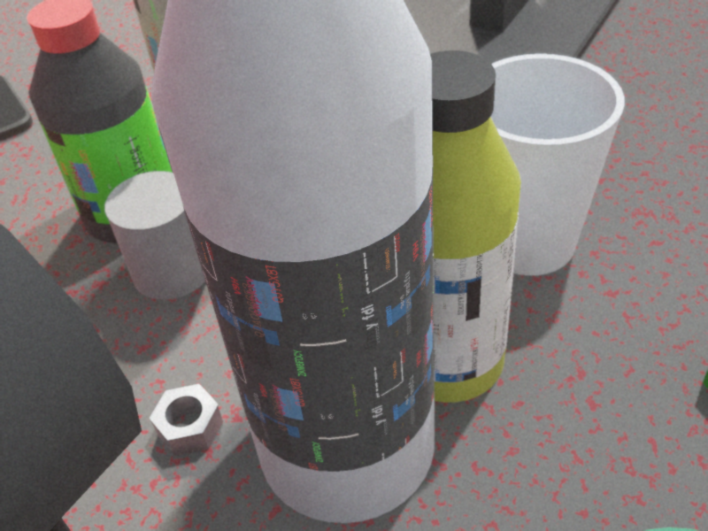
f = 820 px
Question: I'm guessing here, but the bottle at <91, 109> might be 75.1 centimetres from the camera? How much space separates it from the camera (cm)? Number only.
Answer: 39.2

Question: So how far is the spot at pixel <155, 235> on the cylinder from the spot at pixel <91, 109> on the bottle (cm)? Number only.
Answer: 6.8

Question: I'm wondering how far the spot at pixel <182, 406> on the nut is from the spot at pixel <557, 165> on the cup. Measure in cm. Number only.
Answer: 19.6

